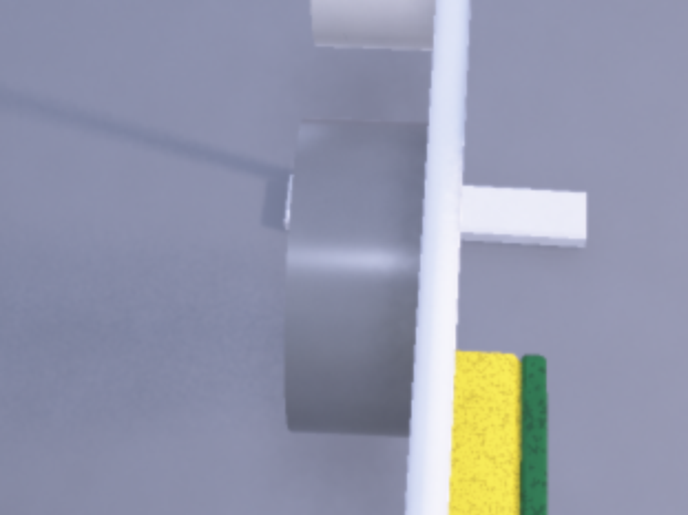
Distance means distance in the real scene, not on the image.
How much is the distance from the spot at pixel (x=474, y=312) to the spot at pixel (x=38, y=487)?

~23.6 centimetres

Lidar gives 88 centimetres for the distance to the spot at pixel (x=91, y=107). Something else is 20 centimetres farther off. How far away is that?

108 centimetres

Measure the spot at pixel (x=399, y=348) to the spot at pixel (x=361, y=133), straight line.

~7.5 centimetres

